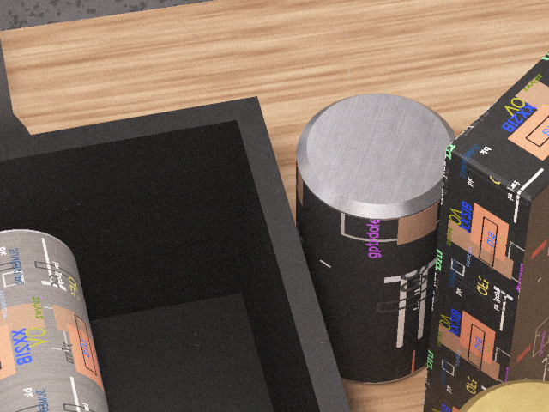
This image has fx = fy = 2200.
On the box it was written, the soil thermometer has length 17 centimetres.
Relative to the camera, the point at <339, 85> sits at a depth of 106 centimetres.
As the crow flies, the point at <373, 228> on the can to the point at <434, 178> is 3 centimetres.
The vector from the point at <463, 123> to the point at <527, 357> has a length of 20 centimetres.
